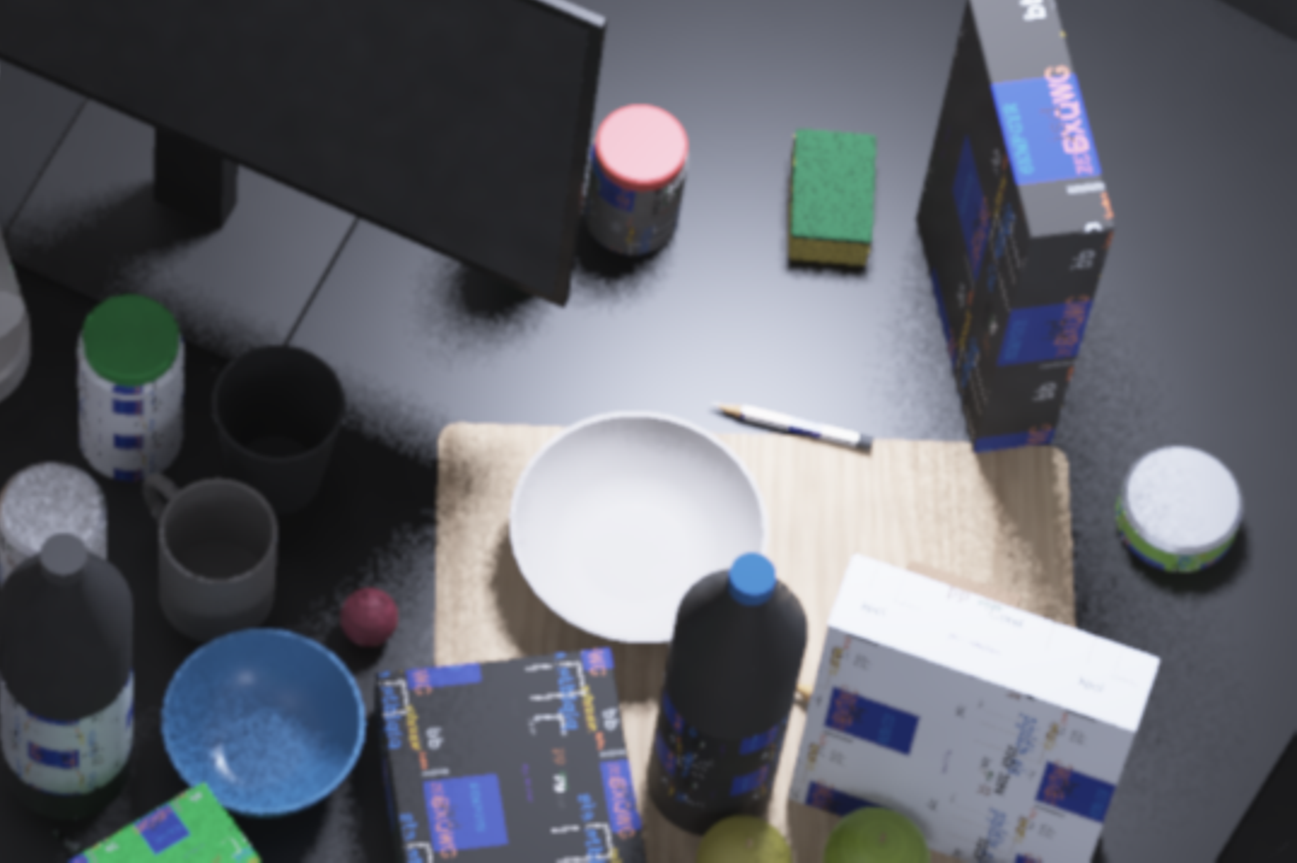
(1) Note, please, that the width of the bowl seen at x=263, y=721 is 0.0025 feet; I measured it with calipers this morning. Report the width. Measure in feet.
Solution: It looks closer to 0.4 feet, so I'd double-check that 0.0025 feet.
